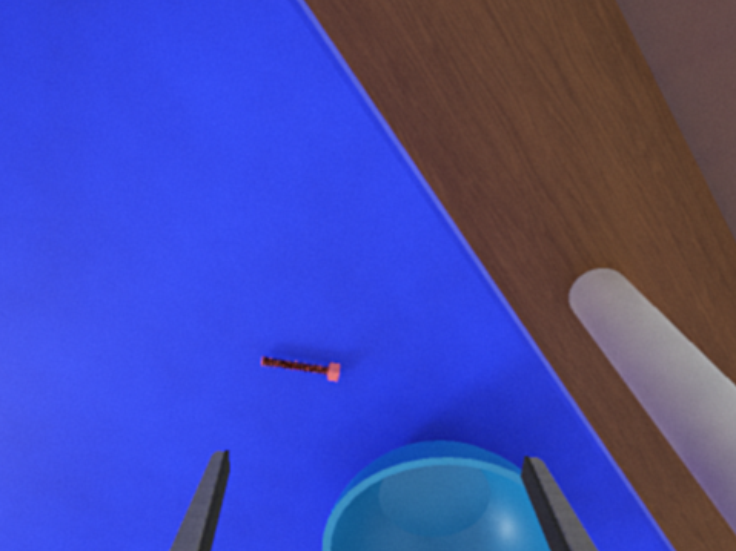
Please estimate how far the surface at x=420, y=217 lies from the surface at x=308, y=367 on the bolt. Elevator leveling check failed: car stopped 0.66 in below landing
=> 2.7 in.
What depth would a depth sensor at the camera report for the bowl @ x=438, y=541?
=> 9.6 in.
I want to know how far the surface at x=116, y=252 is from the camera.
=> 7.7 in.
